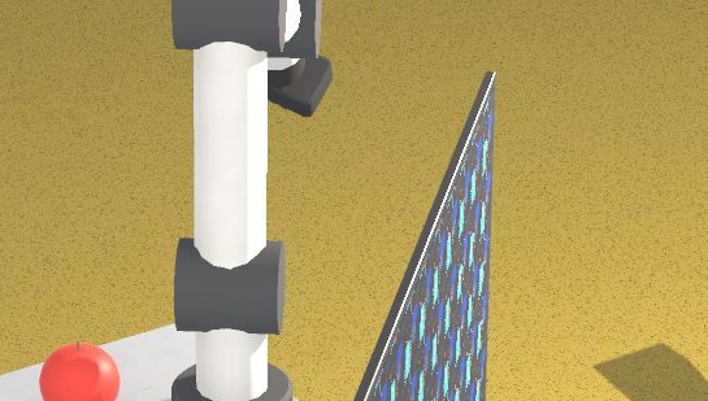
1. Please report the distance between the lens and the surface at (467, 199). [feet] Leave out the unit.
6.9
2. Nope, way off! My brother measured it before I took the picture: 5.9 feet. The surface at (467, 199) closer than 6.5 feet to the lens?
yes
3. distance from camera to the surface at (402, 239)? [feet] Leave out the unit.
13.9
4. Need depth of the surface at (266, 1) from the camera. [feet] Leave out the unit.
6.6
